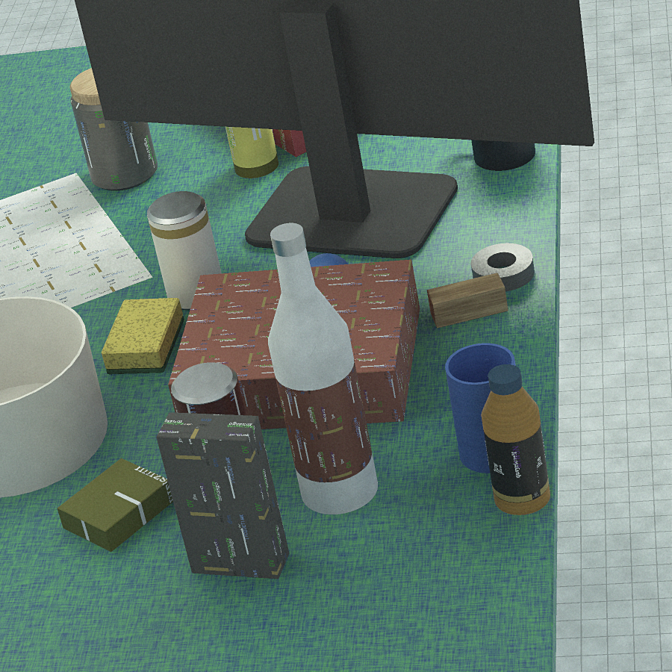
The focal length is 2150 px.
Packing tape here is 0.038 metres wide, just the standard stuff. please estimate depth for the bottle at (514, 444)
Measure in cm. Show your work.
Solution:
Actual size ≈ 5.3 cm
Edge pixels: (485, 443), (542, 435)
Apparent size = √((542 - 485)² + (443 - 435)²) = 58 px
Depth = focal length × actual size / apparent size = 2150 × 5.3 / 58 = 196.5 cm
